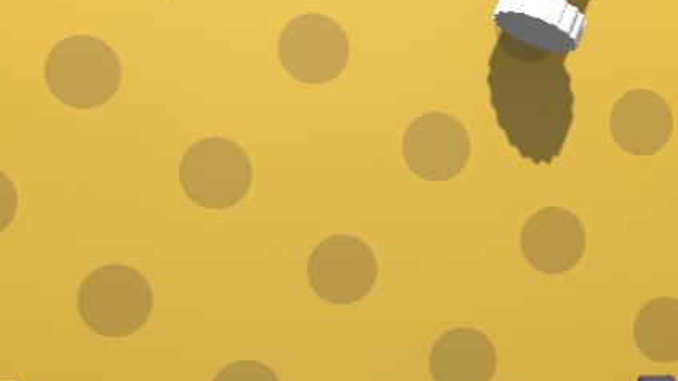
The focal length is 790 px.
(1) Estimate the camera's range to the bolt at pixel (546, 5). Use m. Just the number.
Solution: 0.198
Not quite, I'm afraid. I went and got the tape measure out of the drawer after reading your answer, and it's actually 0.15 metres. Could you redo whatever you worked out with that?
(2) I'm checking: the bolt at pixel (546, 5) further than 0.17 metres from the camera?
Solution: No.
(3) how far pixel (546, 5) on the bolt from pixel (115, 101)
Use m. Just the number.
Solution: 0.087
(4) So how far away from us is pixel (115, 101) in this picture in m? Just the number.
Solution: 0.162
